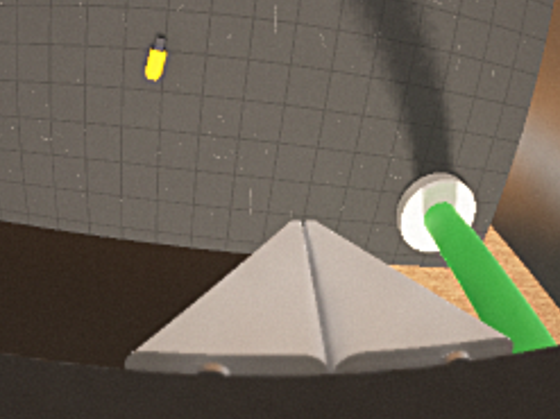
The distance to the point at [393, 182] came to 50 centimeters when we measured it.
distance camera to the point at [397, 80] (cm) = 44
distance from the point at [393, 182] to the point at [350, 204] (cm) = 6
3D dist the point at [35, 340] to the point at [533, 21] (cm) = 96
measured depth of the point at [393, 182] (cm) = 50
